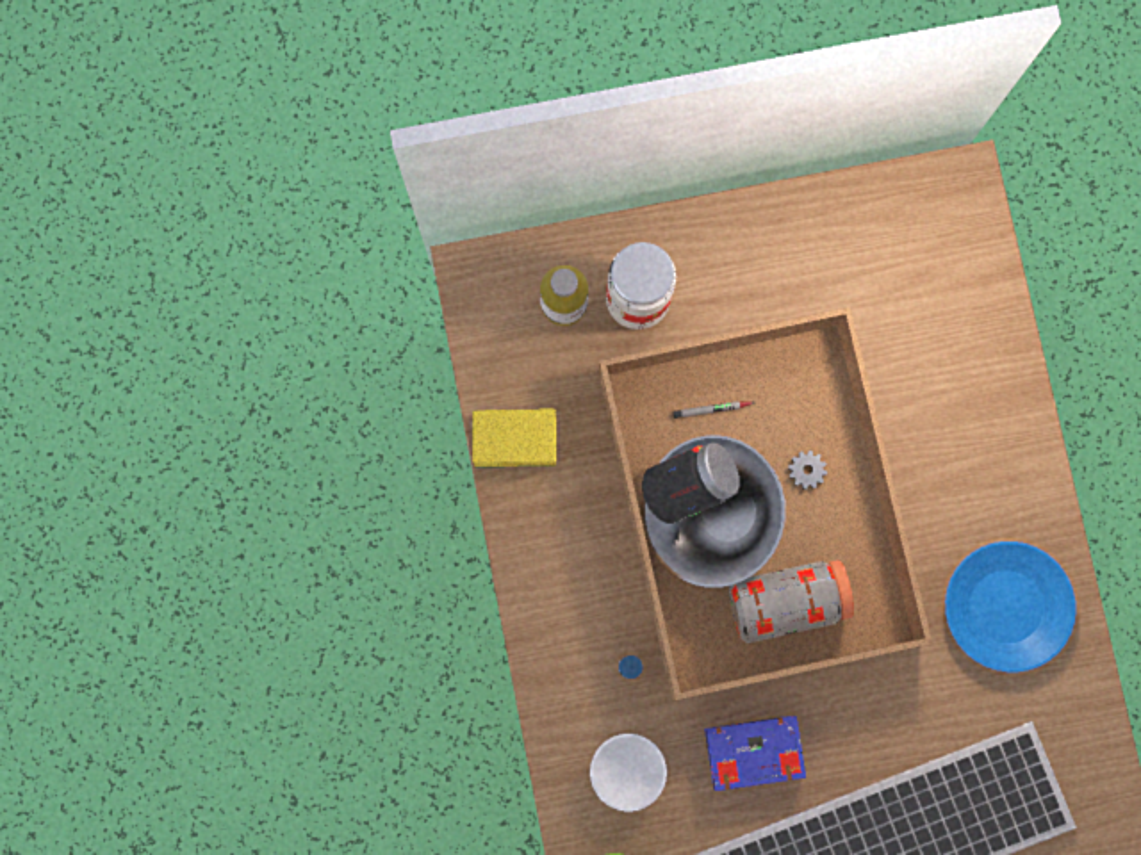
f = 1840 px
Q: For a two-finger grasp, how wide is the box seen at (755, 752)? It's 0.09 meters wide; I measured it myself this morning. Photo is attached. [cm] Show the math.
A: Real size ~ 9.0 cm, as given
There's nothing to calculate: the width is 9.0 cm.
